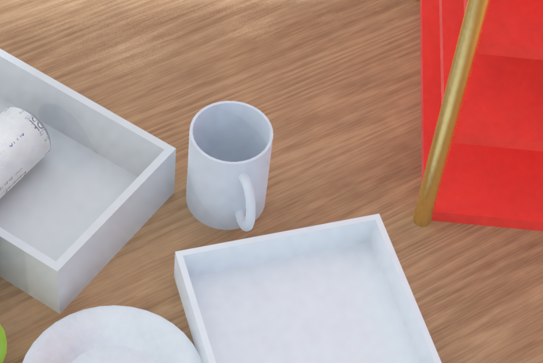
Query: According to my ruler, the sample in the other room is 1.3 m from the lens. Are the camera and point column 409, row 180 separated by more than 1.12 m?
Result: yes
